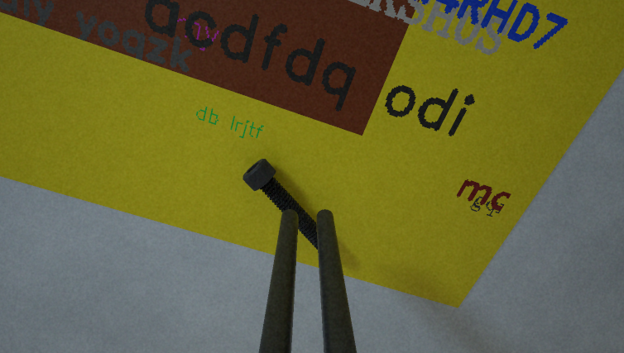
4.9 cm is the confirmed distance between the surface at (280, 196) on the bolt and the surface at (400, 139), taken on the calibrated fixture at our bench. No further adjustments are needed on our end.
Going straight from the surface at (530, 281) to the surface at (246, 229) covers 12.8 cm.
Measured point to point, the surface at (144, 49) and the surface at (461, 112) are 11.2 cm apart.
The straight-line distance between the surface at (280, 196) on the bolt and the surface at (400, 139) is 4.9 cm.
